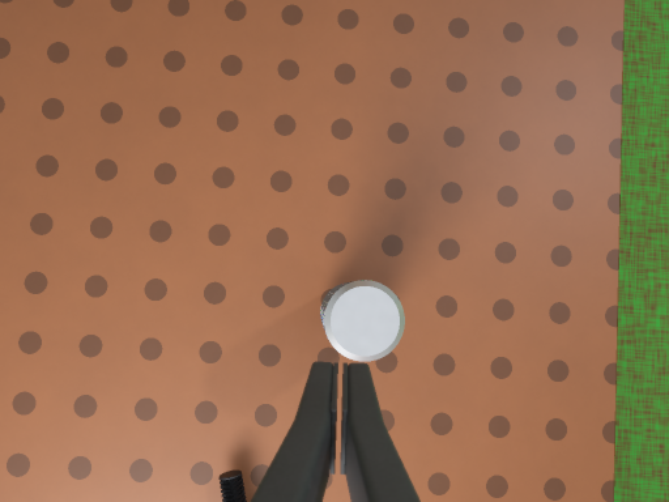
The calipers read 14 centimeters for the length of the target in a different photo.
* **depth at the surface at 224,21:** 50.6 centimeters
